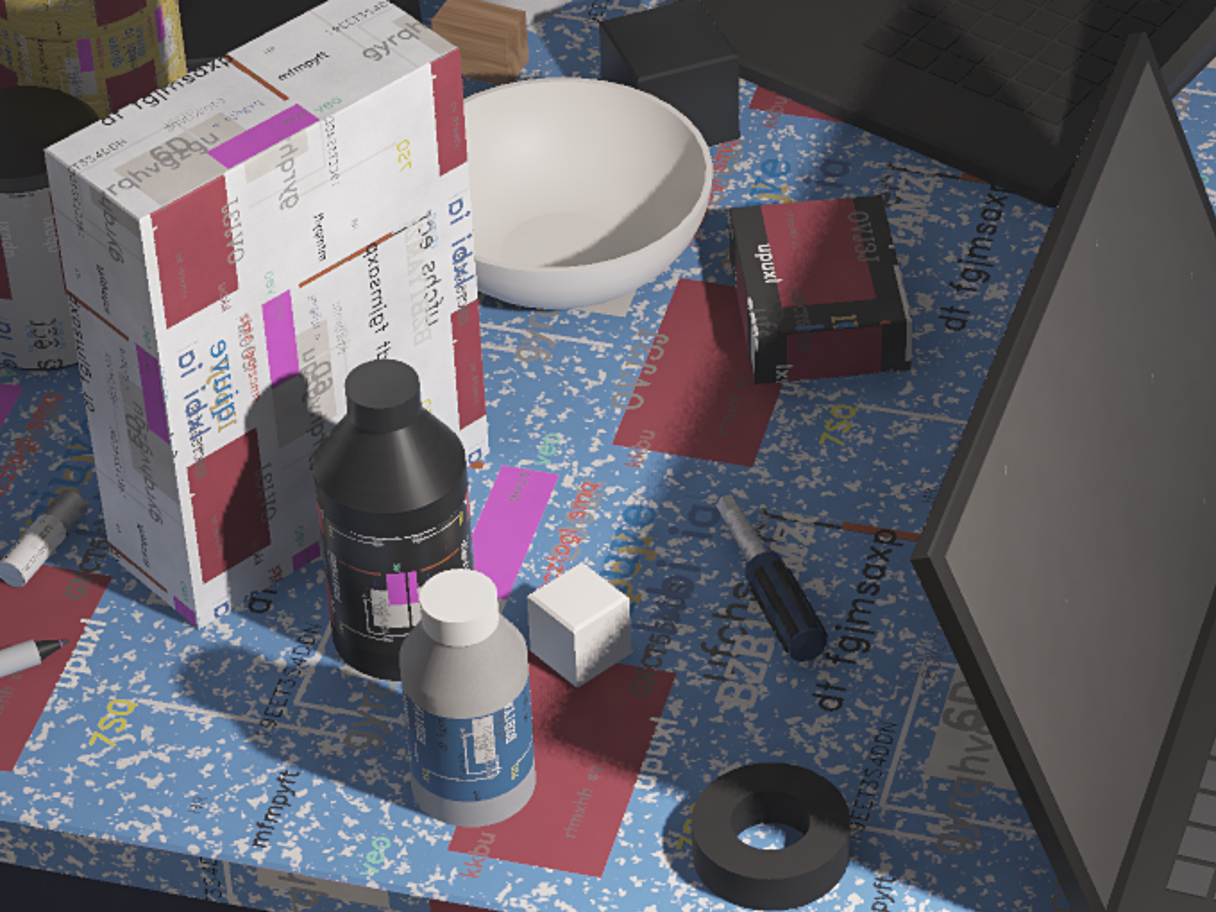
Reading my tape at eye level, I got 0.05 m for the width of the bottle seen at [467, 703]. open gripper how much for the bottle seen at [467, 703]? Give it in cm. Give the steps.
Physical size = 5.0 cm, as given
There's nothing to calculate: the width is 5.0 cm.
